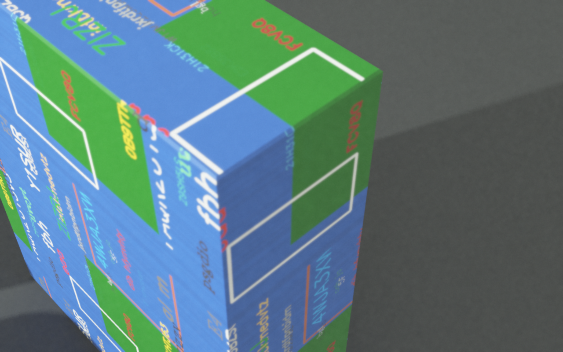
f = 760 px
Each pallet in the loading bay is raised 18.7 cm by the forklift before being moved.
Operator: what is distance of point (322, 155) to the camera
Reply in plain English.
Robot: Relative to the camera, point (322, 155) sits at a depth of 20.5 cm.
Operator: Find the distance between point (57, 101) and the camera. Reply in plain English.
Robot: The camera sees point (57, 101) at a depth of 22.8 cm.
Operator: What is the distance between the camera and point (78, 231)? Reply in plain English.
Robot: Point (78, 231) has a depth from the camera of 28.8 cm.
